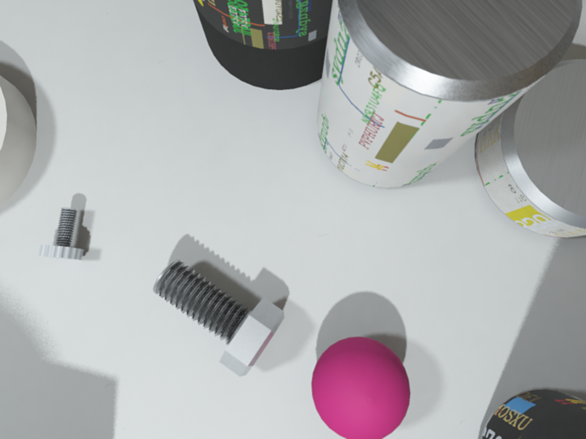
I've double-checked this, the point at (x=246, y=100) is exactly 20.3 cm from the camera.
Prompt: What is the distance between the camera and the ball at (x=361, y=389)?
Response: about 14.4 cm

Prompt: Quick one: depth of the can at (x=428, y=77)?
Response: about 10.1 cm

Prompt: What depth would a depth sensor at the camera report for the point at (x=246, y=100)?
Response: 20.3 cm

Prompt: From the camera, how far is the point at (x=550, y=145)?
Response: about 16.7 cm

